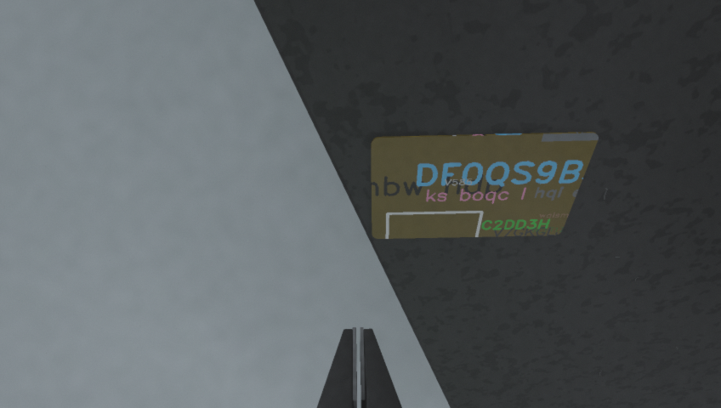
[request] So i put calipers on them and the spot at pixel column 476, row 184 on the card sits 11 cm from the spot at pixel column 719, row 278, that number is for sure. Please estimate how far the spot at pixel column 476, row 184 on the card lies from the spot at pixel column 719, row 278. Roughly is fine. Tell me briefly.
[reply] 11 cm
